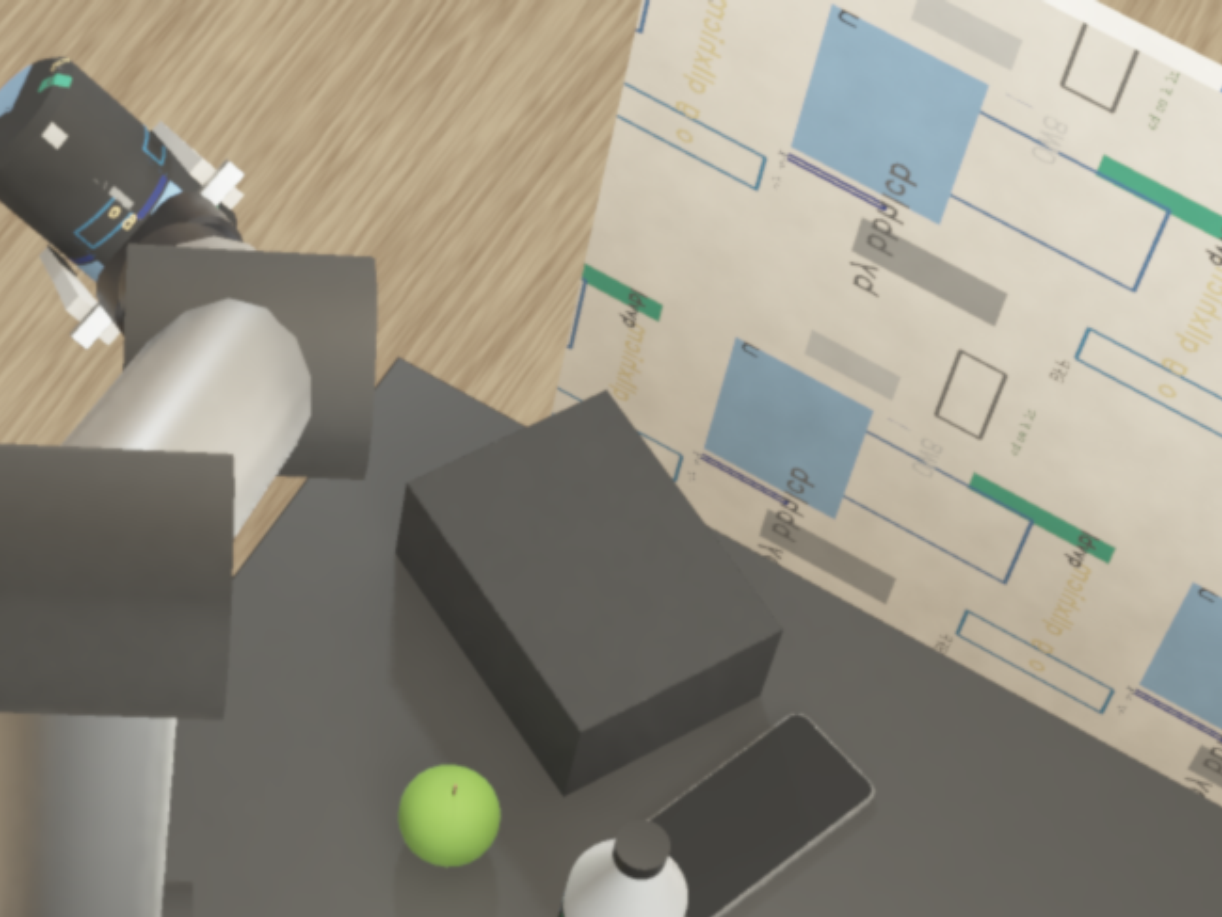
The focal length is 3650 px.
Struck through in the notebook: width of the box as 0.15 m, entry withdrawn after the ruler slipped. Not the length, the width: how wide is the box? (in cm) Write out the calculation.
Distance ≈ 220.6 cm
Edge pixels: (472, 665), (695, 511)
Size in the image = √((695 - 472)² + (665 - 511)²) = 271 px
Physical size = distance · size in the image / focal length = 220.6 · 271 / 3650 = 16.4 cm
